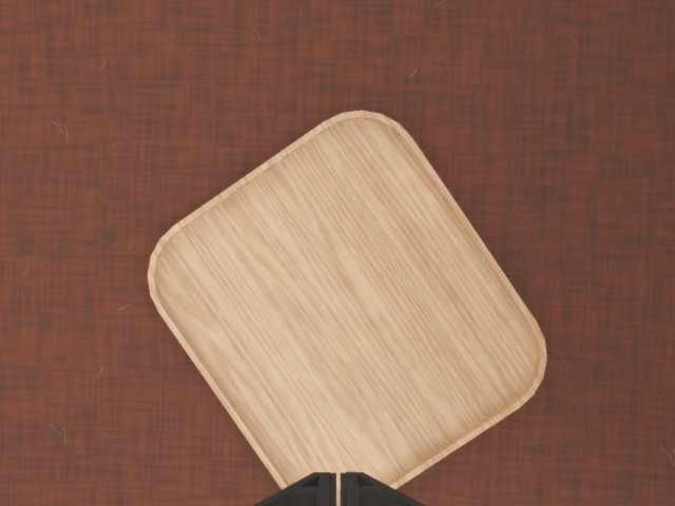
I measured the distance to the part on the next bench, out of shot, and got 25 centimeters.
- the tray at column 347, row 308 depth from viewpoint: 39.4 centimeters
